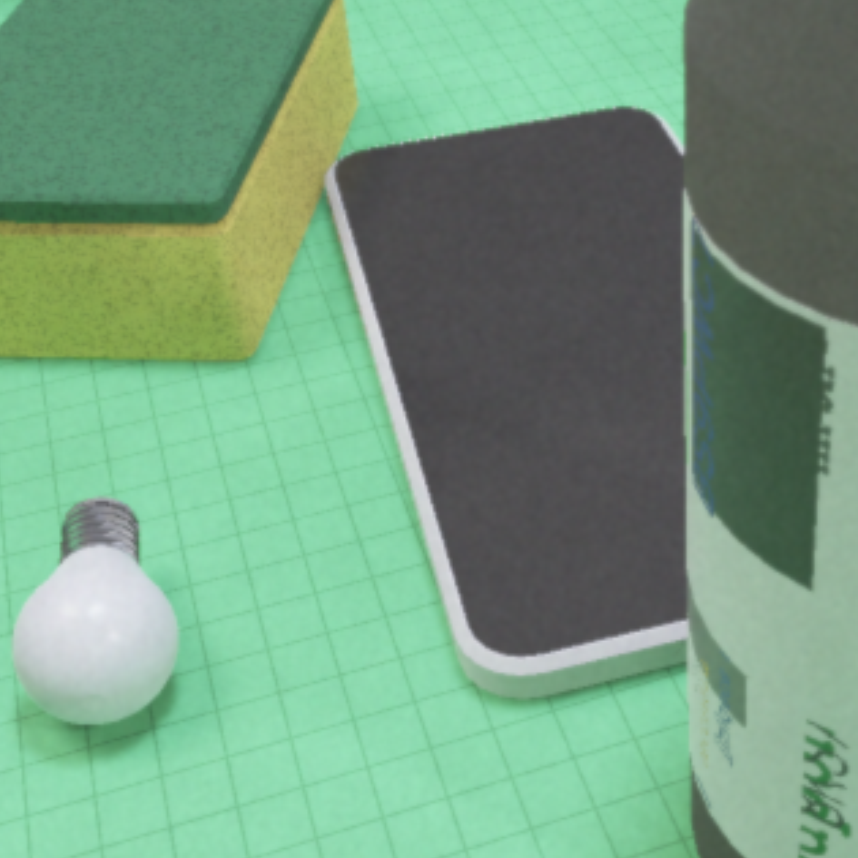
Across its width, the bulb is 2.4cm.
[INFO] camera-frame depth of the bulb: 25.8cm
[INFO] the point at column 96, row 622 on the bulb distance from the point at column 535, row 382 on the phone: 10.3cm
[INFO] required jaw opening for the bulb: 2.4cm
